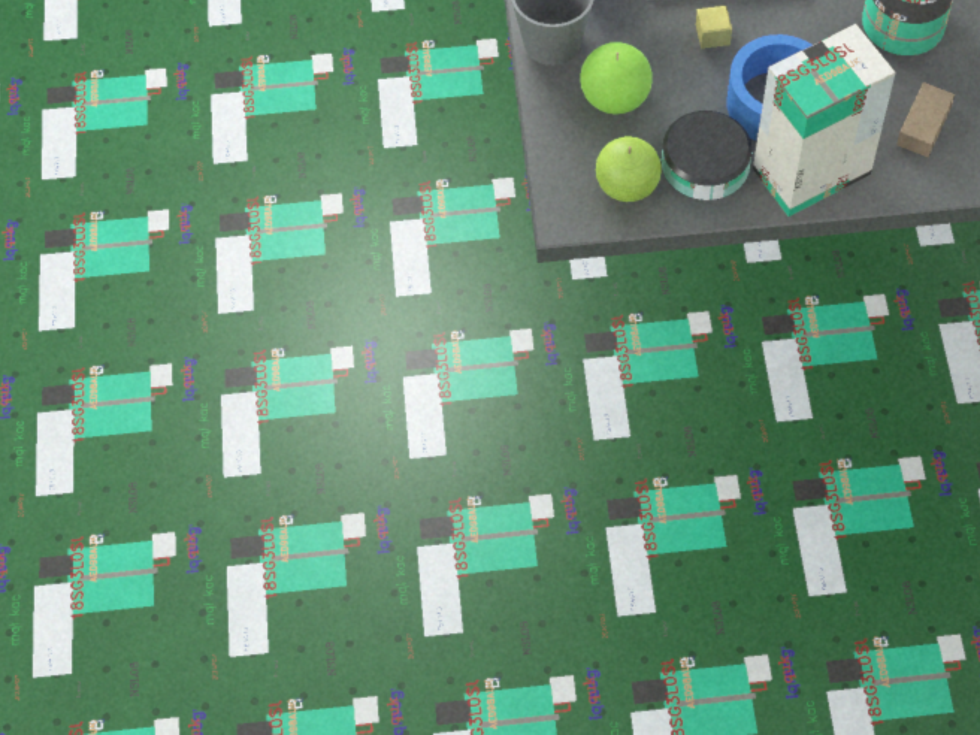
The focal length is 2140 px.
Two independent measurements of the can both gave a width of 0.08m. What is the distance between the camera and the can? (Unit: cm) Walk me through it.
True size = 8.0 cm (from the question)
Opposite edges: (662, 155), (750, 155)
Size in the image = 750 − 662 = 88 px
Distance from the camera = focal length × true size / size in the image = 2140 × 8.0 / 88 = 194.5 cm
